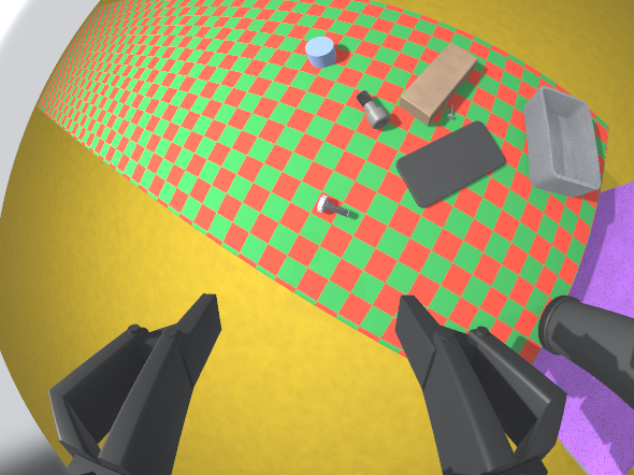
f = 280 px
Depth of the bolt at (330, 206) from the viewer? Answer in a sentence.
The camera is 37 cm from the bolt at (330, 206).

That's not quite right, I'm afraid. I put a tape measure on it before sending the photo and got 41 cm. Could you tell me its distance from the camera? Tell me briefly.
41 cm from the camera.

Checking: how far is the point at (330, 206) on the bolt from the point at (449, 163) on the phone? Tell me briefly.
19.8 cm

